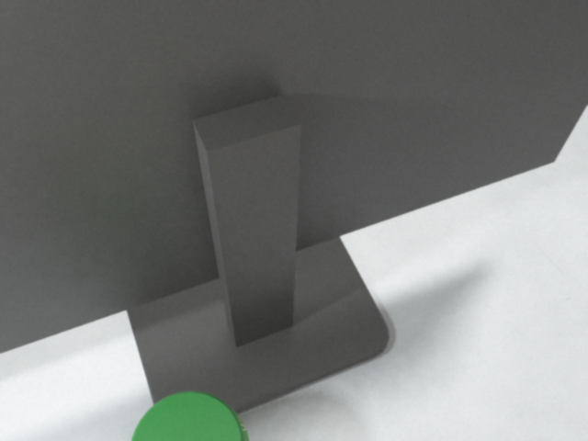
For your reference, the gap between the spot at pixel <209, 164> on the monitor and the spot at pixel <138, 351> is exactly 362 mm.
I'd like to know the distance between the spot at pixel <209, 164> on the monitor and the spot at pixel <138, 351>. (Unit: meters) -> 0.362 metres
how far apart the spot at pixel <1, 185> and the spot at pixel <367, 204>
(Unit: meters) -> 0.359 metres
